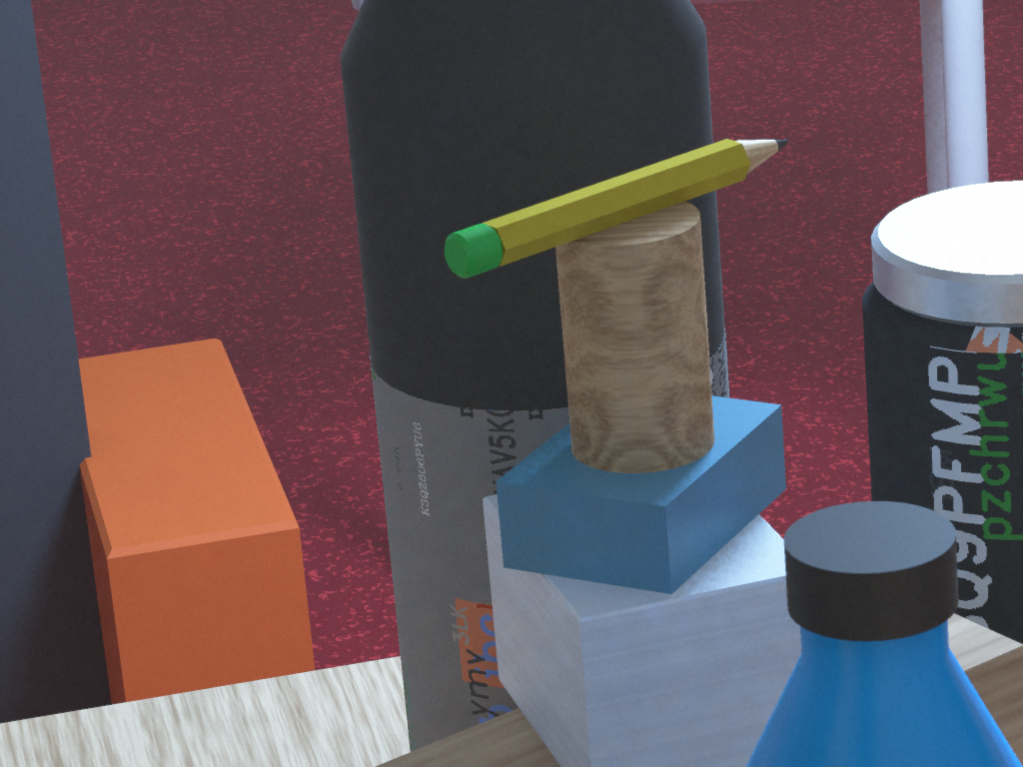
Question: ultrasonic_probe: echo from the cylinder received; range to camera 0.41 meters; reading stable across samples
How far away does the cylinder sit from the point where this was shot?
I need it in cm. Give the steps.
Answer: Distance from the camera = 41.0 cm (given)
Answer: 41.0 cm
